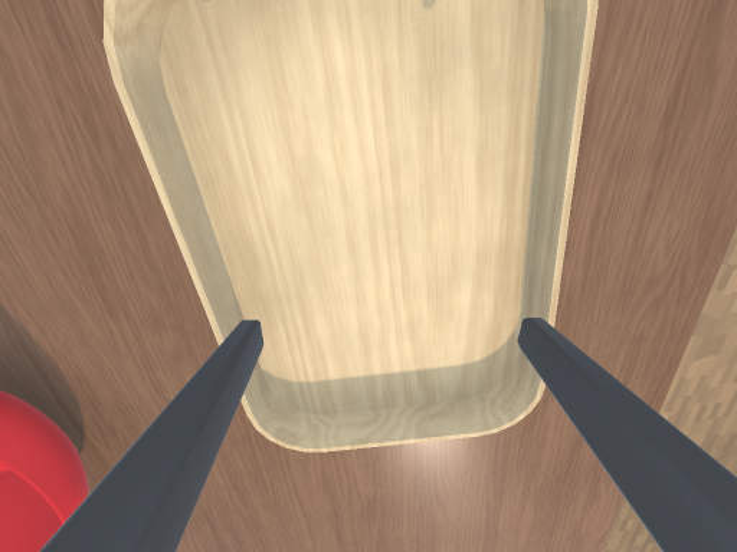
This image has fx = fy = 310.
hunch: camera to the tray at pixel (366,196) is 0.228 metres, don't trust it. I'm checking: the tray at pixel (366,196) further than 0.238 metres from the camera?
No

